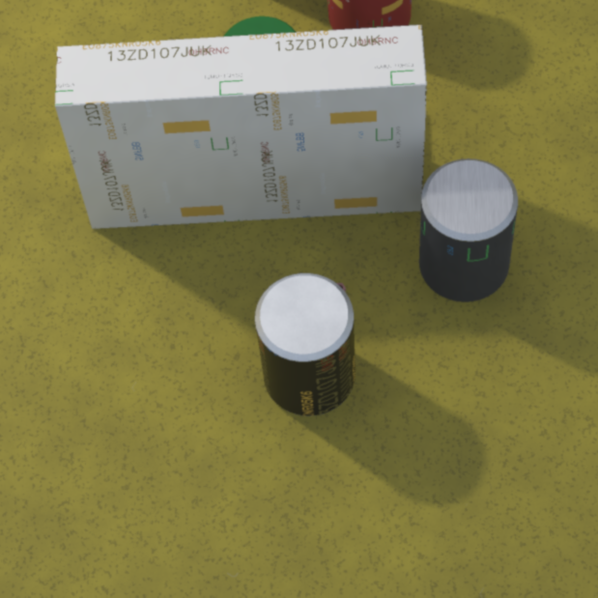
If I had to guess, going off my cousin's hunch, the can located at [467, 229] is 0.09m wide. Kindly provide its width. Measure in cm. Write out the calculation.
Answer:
Distance ≈ 132.3 cm
Opposite edges: (421, 228), (513, 232)
Size in pixels = √((513 - 421)² + (232 - 228)²) = 92 px
Focal length ≈ 1710 px
Real size = distance · size in pixels / focal length = 132.3 · 92 / 1710 = 7.1 cm
